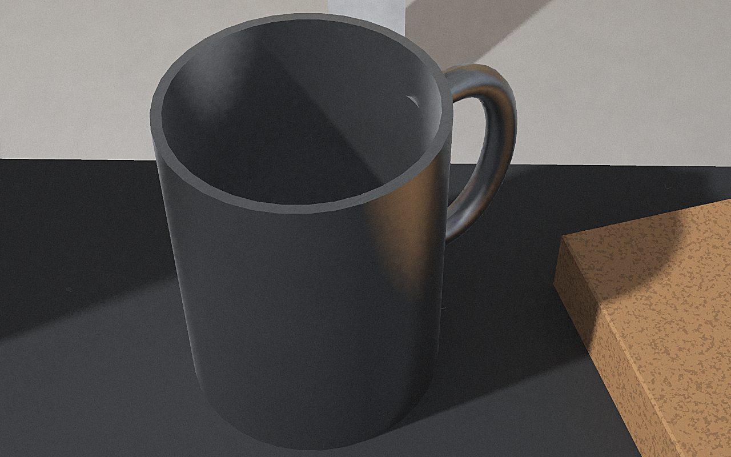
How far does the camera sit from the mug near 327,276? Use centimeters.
30 cm

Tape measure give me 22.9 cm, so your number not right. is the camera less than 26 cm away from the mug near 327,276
yes

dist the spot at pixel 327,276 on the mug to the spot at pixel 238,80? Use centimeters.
5.7 cm

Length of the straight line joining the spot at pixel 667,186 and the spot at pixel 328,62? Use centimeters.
11.7 cm

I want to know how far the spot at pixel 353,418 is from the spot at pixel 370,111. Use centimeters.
6.9 cm

